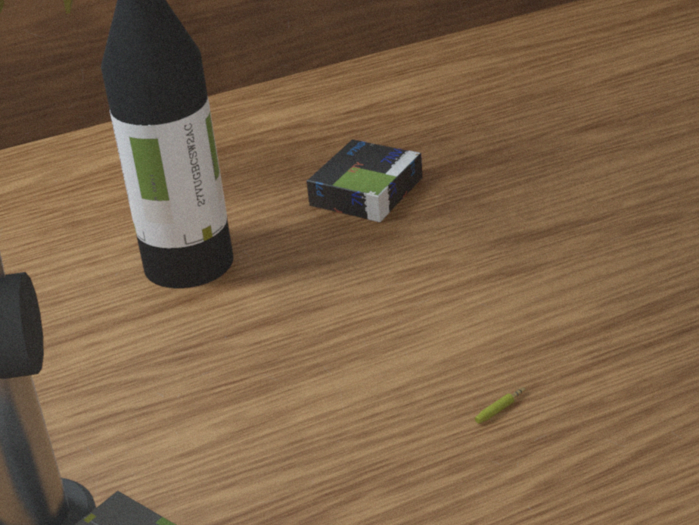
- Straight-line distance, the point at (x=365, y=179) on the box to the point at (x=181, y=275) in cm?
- 18.7 centimetres or so.
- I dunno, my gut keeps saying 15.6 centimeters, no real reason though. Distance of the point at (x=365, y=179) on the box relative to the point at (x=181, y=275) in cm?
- Close to 18.7 centimetres.
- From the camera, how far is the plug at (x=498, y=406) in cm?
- The plug at (x=498, y=406) sits about 85.5 centimetres away.
